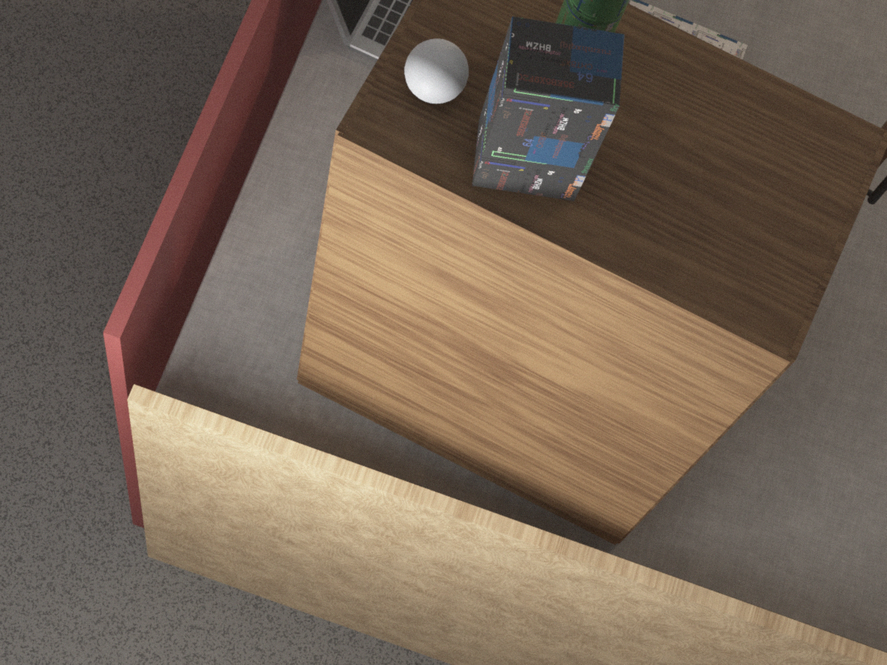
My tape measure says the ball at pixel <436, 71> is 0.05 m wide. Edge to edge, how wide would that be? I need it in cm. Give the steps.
Actual size ≈ 5.0 cm (your figure)
Answer: 5.0 cm
